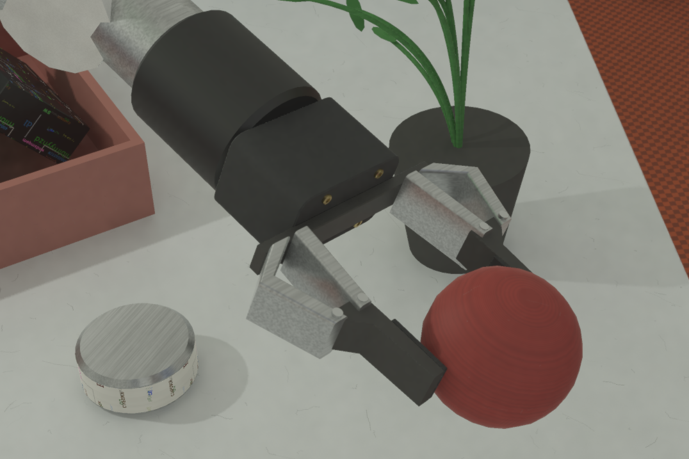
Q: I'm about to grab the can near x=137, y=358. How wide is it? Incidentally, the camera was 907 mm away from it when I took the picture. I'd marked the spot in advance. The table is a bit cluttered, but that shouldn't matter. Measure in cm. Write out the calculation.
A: Distance = 90.7 cm (your figure)
Endpoints: (78, 370), (196, 346)
Size in the image = √((196 - 78)² + (370 - 346)²) = 120 px
Focal length ≈ 1280 px
Physical size = distance · size in the image / focal length = 90.7 · 120 / 1280 = 8.5 cm
